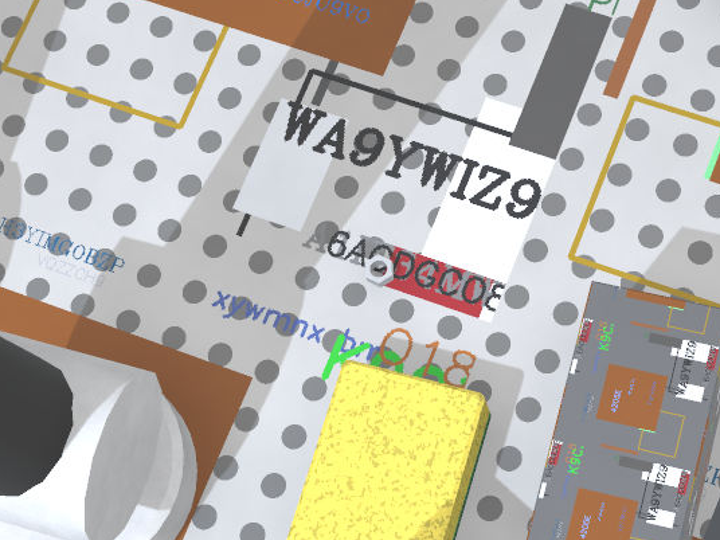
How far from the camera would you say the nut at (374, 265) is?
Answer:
It's about 1.035m away.
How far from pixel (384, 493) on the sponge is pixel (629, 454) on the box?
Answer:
Estimated: 0.118m.
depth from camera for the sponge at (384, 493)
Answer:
0.968m or so.
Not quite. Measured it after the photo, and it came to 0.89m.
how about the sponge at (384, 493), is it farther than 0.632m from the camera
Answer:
Yes.
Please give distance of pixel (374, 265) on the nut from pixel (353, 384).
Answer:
0.068m
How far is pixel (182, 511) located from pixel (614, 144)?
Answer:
I get 0.248m.
